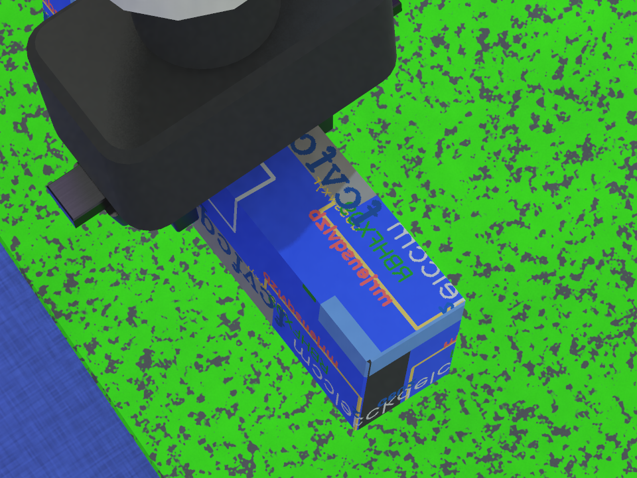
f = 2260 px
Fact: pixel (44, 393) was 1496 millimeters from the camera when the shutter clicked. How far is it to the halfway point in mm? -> 748
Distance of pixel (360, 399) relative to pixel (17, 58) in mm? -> 339
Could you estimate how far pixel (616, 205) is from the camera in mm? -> 901
